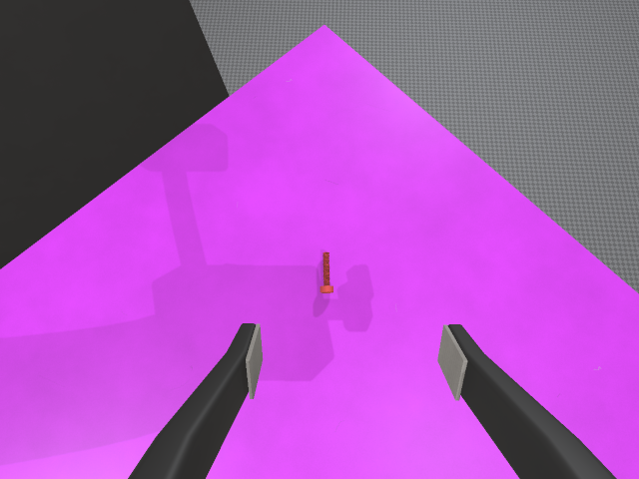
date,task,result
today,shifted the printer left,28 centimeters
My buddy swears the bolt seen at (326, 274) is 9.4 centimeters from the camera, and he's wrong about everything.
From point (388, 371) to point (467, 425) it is 5.9 centimeters.
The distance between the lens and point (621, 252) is 95.2 centimeters.
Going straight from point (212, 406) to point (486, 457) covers 19.5 centimeters.
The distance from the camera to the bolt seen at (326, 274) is 23.5 centimeters.
